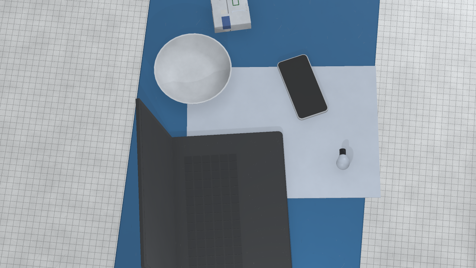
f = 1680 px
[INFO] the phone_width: 7 cm.
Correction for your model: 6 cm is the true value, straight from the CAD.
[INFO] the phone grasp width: 6 cm.
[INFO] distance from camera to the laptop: 302 cm.
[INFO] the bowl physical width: 14 cm.
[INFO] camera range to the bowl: 313 cm.
